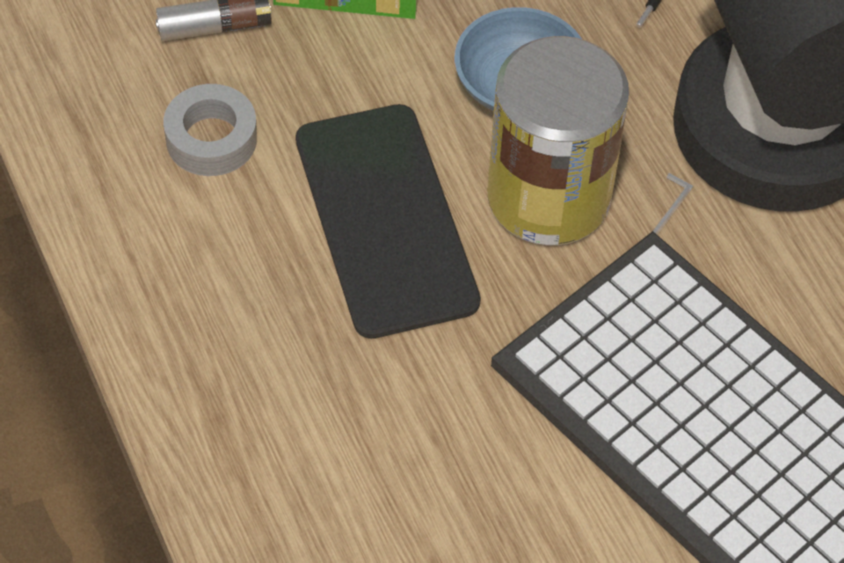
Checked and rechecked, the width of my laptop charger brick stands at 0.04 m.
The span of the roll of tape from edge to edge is 0.05 m.
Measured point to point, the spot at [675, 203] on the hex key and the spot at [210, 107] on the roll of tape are 0.29 m apart.
